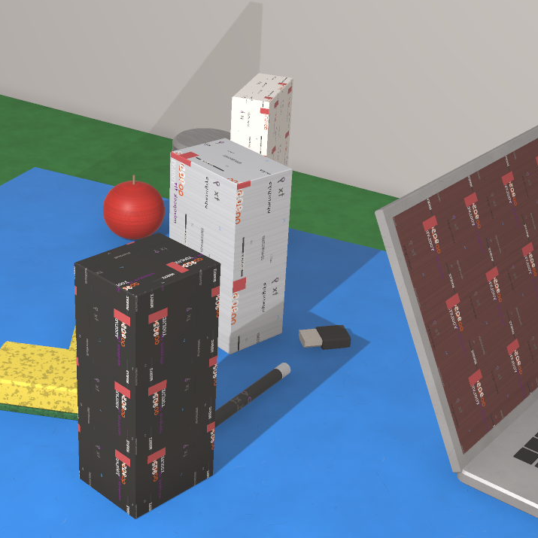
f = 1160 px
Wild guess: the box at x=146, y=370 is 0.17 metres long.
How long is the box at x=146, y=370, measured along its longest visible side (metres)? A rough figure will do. 0.2
